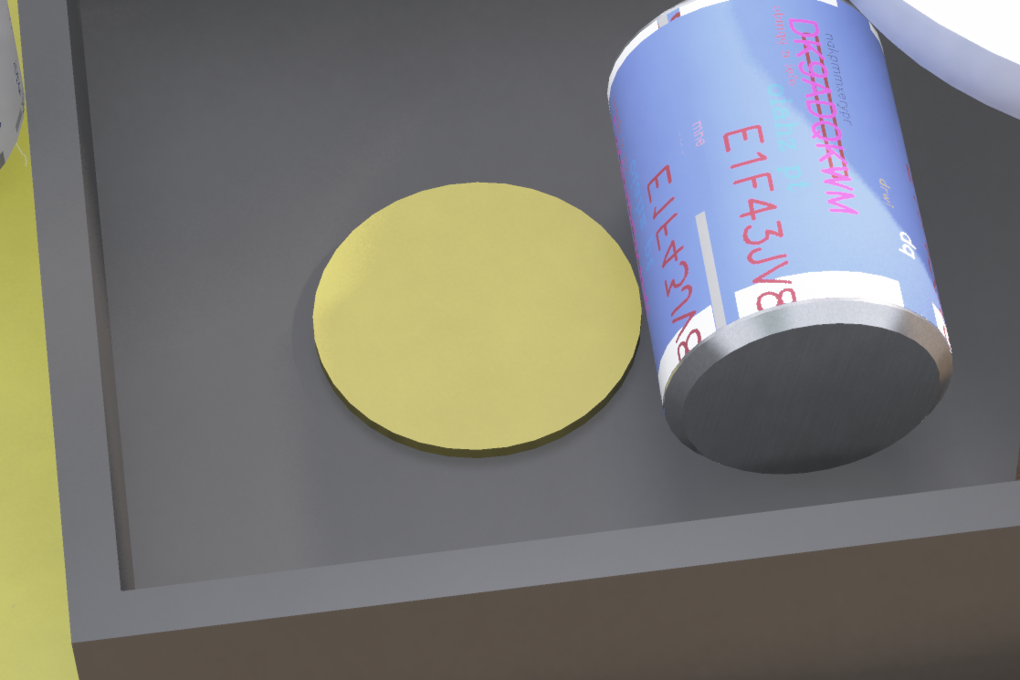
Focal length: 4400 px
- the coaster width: 0.087 m.
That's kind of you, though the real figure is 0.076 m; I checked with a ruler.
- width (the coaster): 0.076 m.
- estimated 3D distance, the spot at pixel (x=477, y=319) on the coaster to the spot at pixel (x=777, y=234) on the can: 0.094 m.
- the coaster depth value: 1.02 m.
